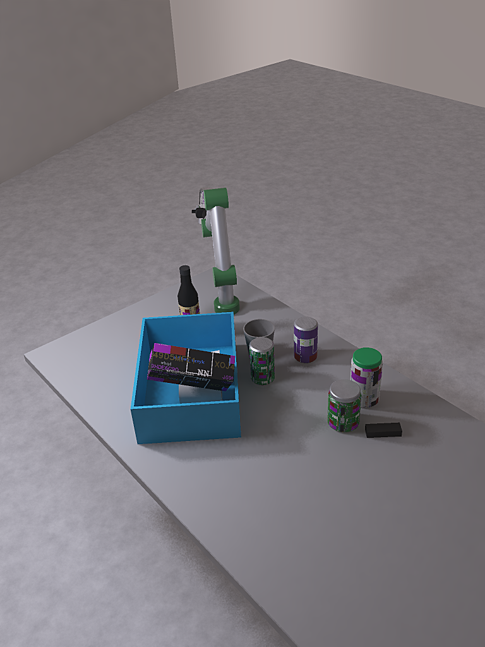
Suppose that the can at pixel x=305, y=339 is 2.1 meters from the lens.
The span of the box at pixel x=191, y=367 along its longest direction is 0.24 meters.
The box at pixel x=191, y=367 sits 1.85 meters from the camera.
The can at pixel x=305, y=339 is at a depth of 2.1 meters.
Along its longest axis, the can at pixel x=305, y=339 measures 0.15 meters.
